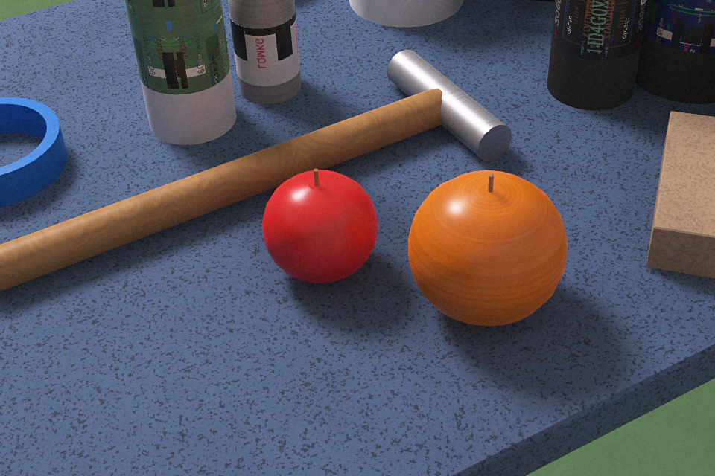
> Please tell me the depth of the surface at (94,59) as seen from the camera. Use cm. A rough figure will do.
About 80 centimetres.
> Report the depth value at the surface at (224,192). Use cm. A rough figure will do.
About 64 centimetres.
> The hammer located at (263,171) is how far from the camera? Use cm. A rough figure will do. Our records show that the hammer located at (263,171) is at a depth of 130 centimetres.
130 centimetres.
